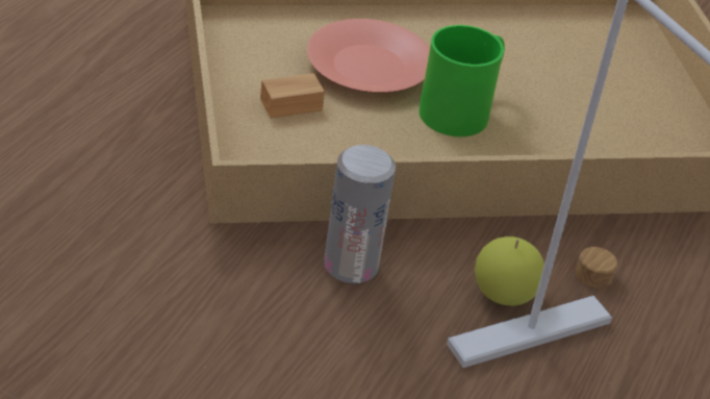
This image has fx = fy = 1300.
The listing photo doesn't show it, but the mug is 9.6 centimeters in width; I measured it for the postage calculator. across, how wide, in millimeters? 96 millimeters
